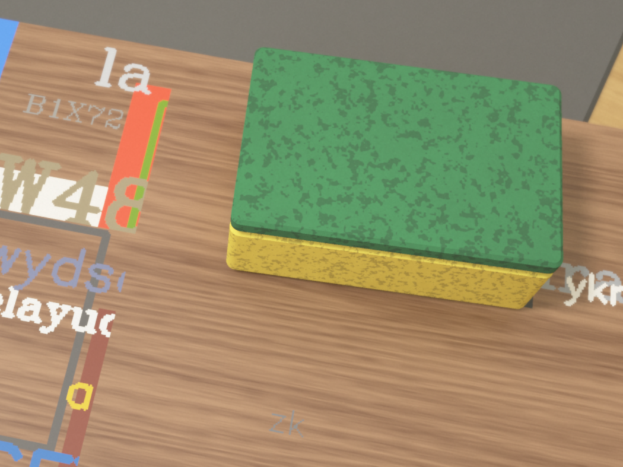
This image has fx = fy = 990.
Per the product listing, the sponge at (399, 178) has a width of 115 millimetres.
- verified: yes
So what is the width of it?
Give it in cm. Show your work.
Real span = 11.5 cm (as stated)
There's nothing to calculate: the width is 11.5 cm.
